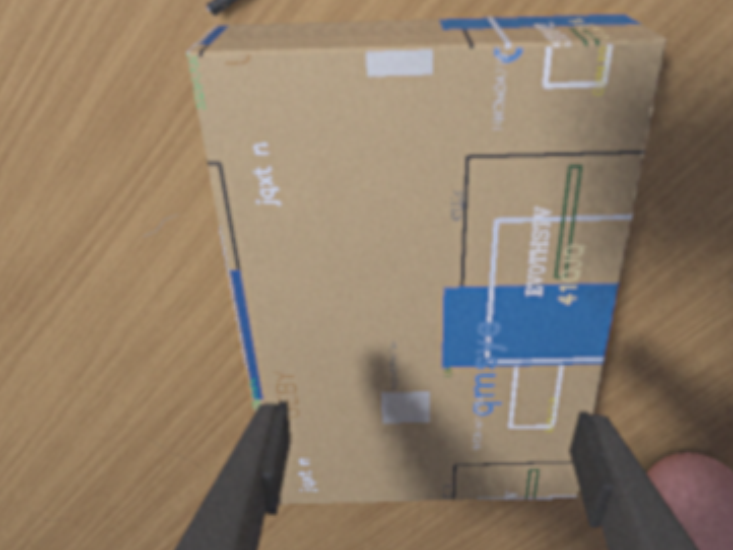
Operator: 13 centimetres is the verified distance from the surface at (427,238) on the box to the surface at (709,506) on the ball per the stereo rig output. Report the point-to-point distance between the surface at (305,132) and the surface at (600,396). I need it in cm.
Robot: It comes to 13.6 centimetres.
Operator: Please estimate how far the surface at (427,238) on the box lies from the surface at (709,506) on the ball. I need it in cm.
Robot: I'll go with the given 13 centimetres.
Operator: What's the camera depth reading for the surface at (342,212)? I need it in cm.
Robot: It's 13.3 centimetres away.
